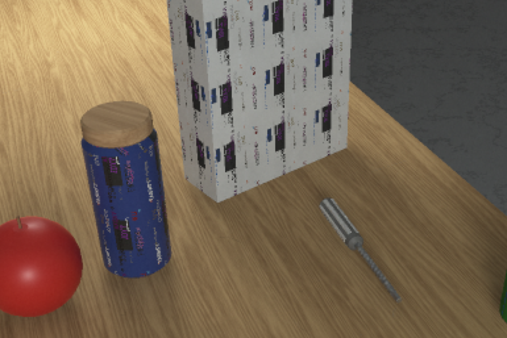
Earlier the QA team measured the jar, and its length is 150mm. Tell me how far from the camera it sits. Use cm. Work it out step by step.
Physical size = 15.0 cm (as stated)
Endpoints: (114, 101), (136, 277)
Size in the image = √((136 − 114)² + (277 − 101)²) = 177 px
Focal length ≈ 770 px
Distance from the camera = focal length × physical size / size in the image = 770 × 15.0 / 177 = 65.3 cm
